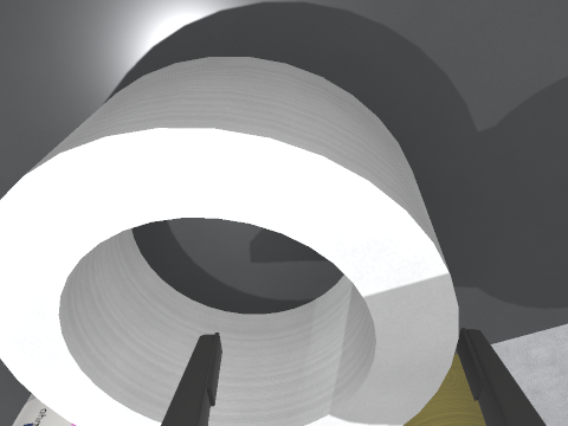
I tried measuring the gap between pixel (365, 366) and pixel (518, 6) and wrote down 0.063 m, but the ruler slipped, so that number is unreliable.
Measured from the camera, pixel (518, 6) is 0.11 m away.
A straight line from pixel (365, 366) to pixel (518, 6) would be 0.098 m long.
